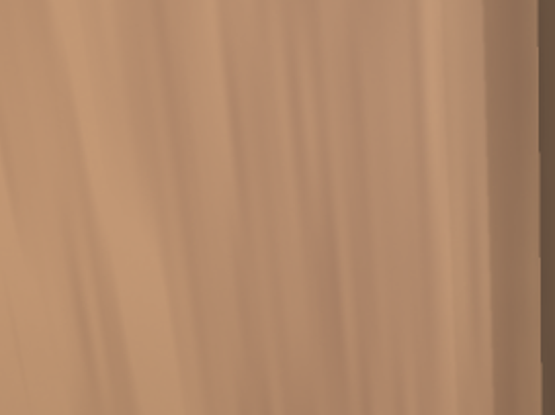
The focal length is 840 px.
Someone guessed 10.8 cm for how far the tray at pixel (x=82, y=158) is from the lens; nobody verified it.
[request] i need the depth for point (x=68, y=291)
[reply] Approximately 12.5 cm.
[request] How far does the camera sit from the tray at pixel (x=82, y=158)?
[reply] Approximately 12 cm.
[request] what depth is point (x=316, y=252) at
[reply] Approximately 13 cm.
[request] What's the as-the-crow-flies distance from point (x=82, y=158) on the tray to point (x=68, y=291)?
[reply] Approximately 2.1 cm.
